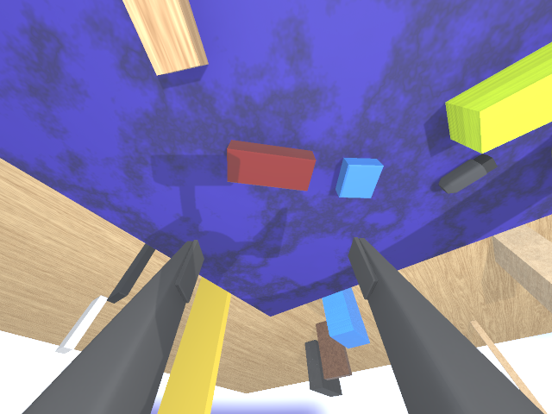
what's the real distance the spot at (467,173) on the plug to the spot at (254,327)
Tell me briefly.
Roughly 280.1 cm.
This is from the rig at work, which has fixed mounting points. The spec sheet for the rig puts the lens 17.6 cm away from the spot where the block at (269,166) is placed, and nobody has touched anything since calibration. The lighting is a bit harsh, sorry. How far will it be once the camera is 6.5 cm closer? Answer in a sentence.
Going by the figure you gave, it's 11.1 cm.
